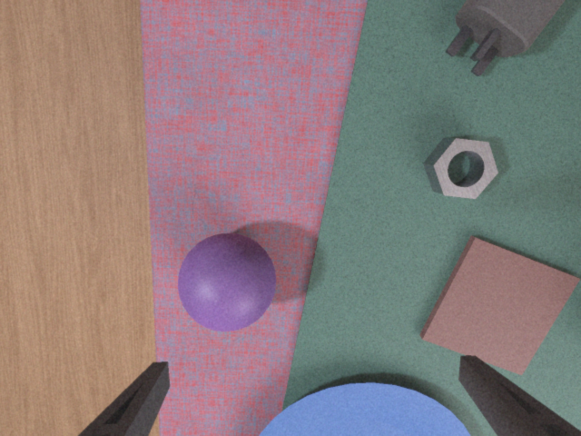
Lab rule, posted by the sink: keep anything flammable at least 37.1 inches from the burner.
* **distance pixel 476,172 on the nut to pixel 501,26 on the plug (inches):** 3.6
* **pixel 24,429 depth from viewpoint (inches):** 49
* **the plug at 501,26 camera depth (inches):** 8.4
